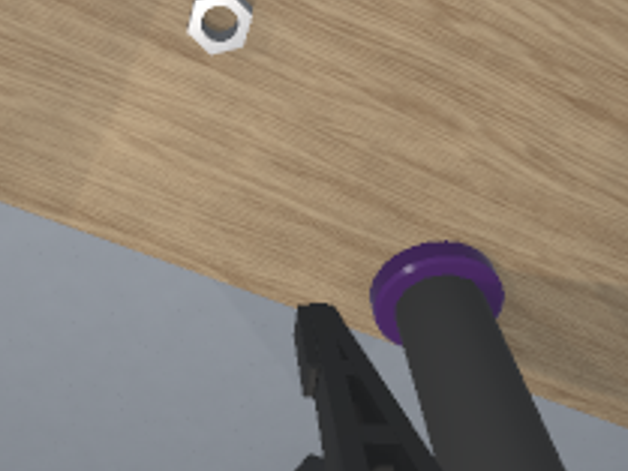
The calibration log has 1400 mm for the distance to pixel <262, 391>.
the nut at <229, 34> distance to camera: 319 mm
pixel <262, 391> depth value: 1400 mm
